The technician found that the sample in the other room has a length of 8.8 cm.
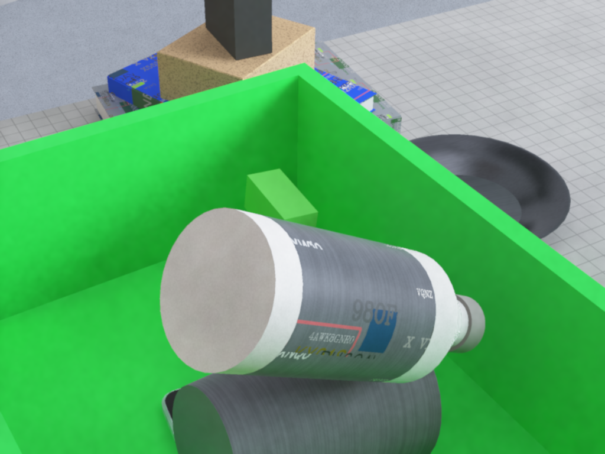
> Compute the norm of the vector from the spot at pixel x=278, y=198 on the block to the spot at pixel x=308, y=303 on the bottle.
23.2 cm
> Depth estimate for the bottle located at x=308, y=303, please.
36.8 cm
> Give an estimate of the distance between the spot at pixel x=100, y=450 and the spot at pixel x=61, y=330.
10.6 cm
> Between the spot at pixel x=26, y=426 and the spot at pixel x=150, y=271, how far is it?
15.3 cm
